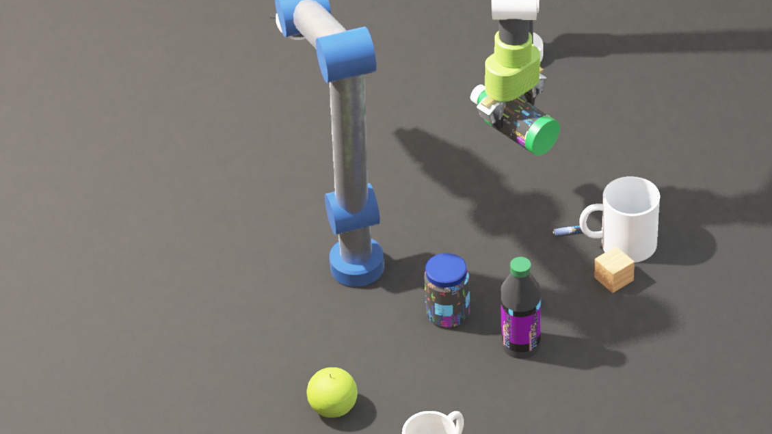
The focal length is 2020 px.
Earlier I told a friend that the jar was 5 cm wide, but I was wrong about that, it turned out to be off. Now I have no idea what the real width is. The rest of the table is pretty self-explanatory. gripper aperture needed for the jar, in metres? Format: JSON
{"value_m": 0.07}
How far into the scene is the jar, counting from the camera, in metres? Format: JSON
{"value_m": 3.07}
